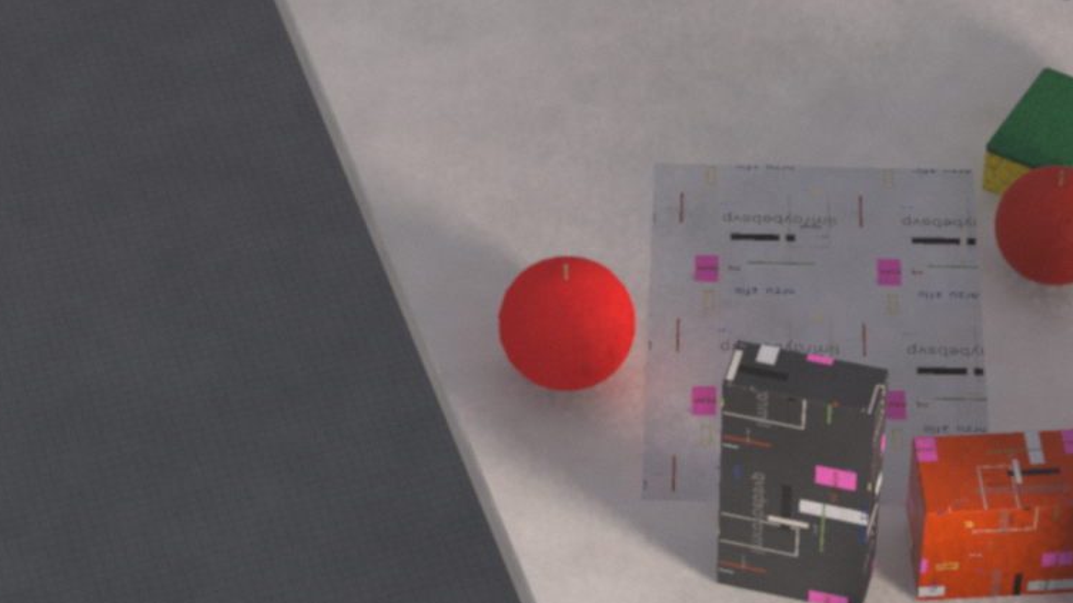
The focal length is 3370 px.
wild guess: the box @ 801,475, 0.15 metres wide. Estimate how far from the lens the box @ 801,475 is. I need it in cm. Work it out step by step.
Real size ≈ 9.1 cm
Edges: (720, 470), (879, 483)
Apparent size = √((879 − 720)² + (483 − 470)²) = 160 px
Depth = focal length × real size ÷ apparent size = 3370 × 9.1 ÷ 160 = 191.7 cm
